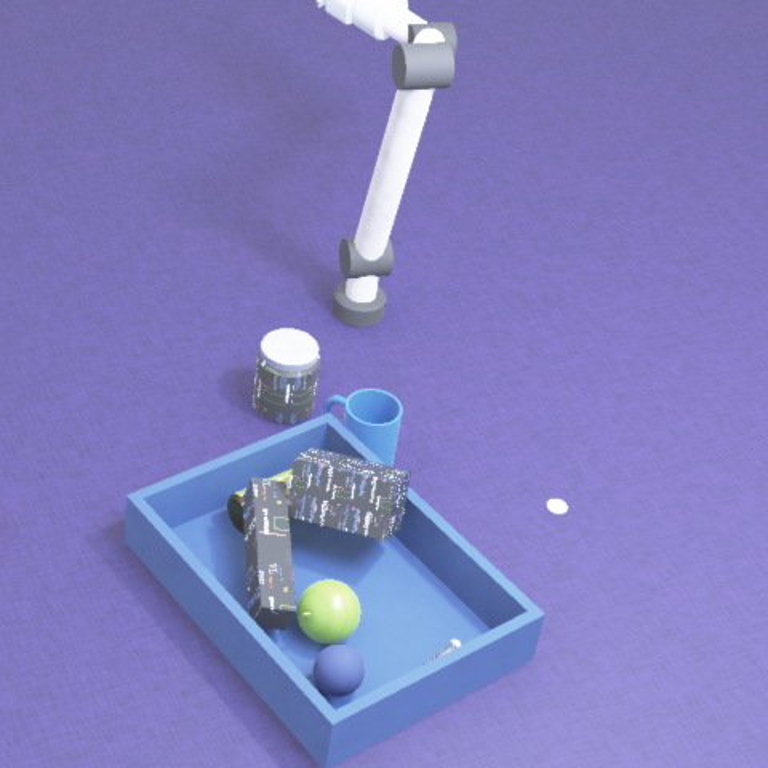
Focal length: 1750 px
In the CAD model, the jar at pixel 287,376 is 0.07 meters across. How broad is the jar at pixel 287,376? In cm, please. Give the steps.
True size ≈ 7.0 cm (as stated)
There's nothing to calculate: the width is 7.0 cm.
